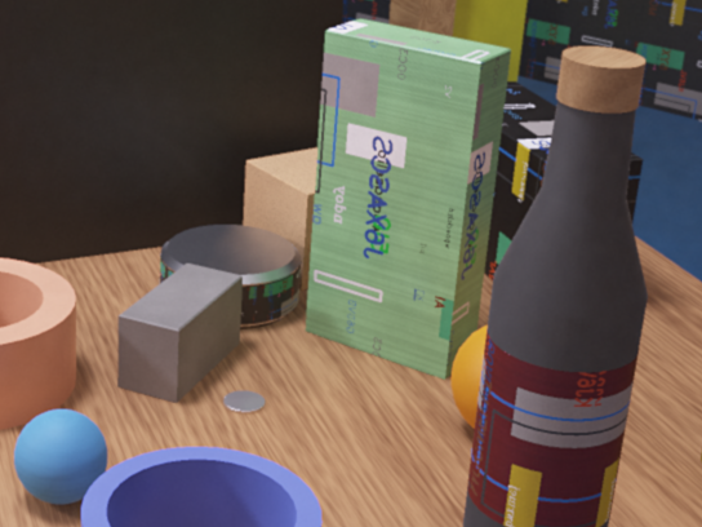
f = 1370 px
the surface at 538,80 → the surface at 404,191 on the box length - 293 cm
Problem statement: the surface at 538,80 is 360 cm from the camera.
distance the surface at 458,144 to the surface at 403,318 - 11 cm
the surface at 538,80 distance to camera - 360 cm
